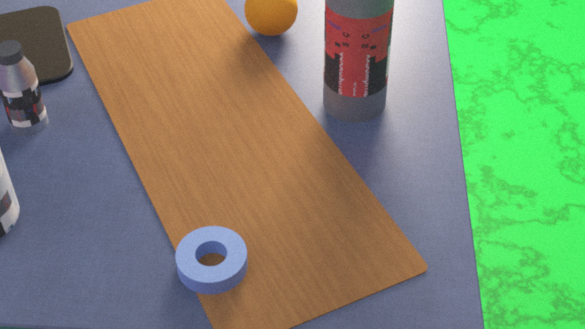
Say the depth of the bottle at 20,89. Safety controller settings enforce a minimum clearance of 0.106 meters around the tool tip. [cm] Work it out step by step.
True size ≈ 4.4 cm
Opposite edges: (0, 93), (37, 82)
Size in pixels = √((37 − 0)² + (93 − 82)²) = 39 px
Focal length ≈ 840 px
Distance from the camera = focal length × true size / size in pixels = 840 × 4.4 / 39 = 94.8 cm
